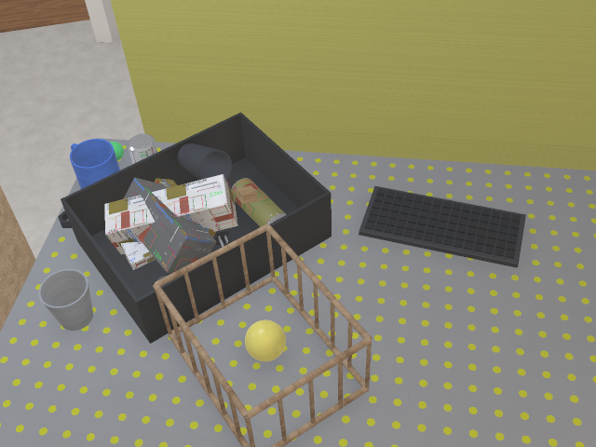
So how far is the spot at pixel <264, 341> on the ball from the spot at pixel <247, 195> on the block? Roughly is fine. I get 32 centimeters.
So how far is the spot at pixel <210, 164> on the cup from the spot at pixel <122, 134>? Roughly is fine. Somewhere around 170 centimeters.
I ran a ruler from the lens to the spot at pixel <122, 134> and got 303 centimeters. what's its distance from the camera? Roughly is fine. From what you told me, 303 centimeters.
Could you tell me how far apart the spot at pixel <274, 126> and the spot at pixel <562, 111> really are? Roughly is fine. It comes to 71 centimeters.
